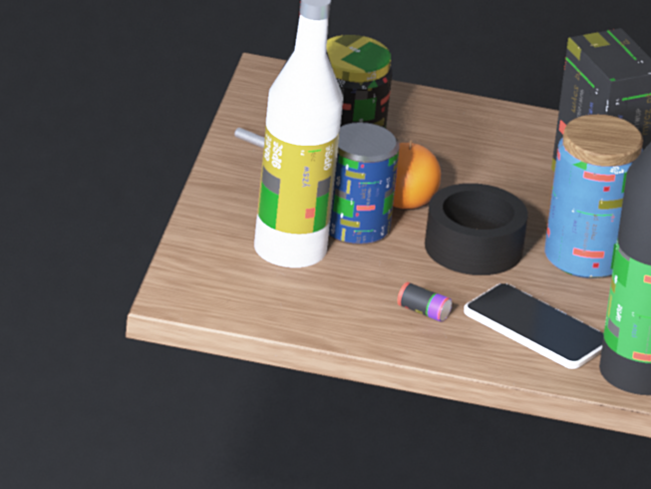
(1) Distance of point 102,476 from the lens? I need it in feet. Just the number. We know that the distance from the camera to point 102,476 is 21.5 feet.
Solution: 21.5
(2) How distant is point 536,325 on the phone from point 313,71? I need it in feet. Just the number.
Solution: 1.2
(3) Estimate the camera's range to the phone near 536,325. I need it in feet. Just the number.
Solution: 18.7
